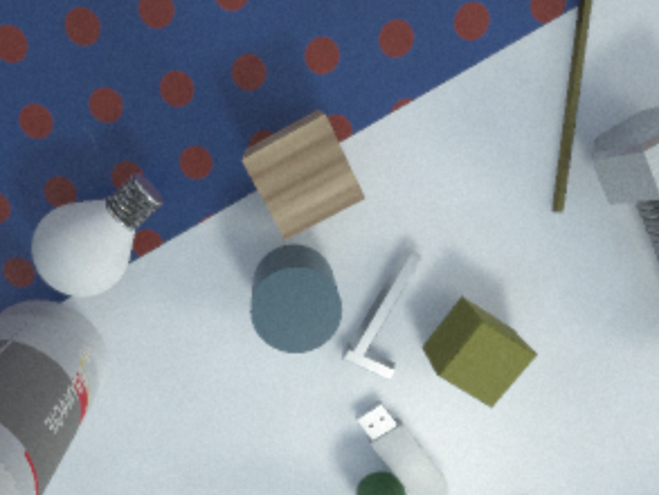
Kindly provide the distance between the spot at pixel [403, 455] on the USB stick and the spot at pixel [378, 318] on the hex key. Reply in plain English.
I'd say 6.2 centimetres.
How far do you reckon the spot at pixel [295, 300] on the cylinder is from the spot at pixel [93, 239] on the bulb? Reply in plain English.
Roughly 6.8 centimetres.
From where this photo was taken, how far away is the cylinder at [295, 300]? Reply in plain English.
That's 20.3 centimetres.
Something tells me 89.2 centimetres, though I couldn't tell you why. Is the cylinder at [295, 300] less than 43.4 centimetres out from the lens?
Yes.
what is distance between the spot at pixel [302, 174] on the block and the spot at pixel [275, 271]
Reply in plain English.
3.2 centimetres
